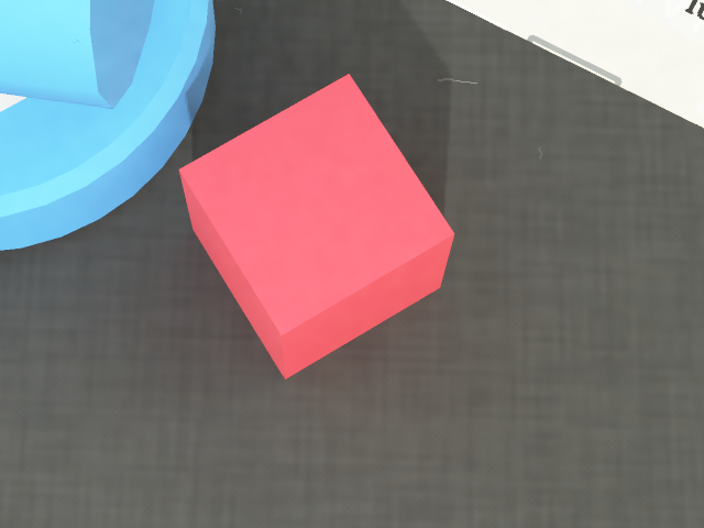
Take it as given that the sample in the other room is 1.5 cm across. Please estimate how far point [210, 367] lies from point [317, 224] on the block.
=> From point [317, 224] on the block to point [210, 367] it is 6.1 cm.
